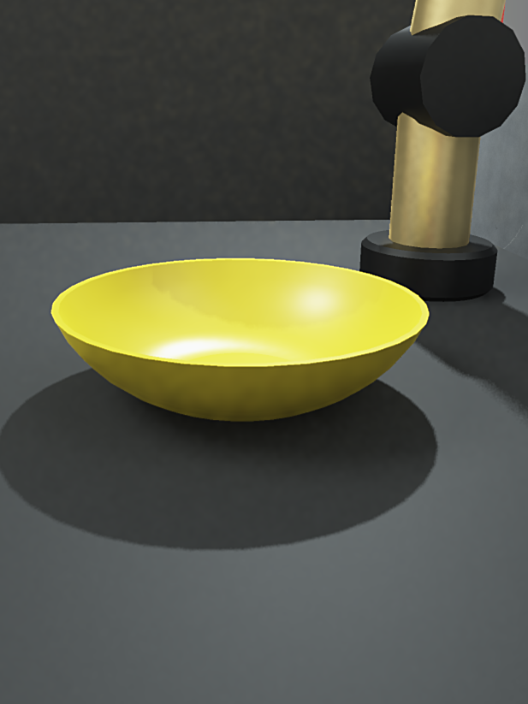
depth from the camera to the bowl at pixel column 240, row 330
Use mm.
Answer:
410 mm
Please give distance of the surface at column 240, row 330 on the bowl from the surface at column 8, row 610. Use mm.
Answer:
230 mm
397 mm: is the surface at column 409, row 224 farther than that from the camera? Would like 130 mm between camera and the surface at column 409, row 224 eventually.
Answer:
Yep
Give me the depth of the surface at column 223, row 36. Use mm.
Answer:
783 mm
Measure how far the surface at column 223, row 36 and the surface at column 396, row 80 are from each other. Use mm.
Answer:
362 mm
